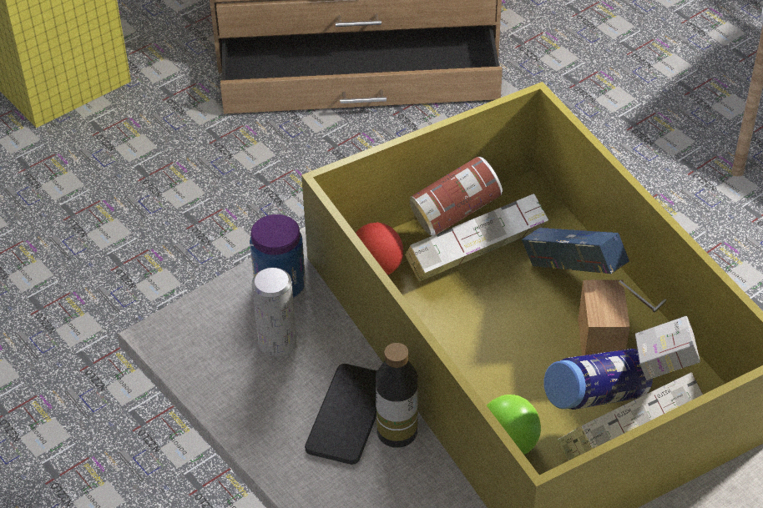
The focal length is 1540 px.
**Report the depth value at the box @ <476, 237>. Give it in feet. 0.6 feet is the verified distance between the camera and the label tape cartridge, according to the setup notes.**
7.3

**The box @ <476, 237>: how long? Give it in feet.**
0.7

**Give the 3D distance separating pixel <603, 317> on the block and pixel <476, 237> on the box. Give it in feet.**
0.8

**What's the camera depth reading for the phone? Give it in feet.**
6.8

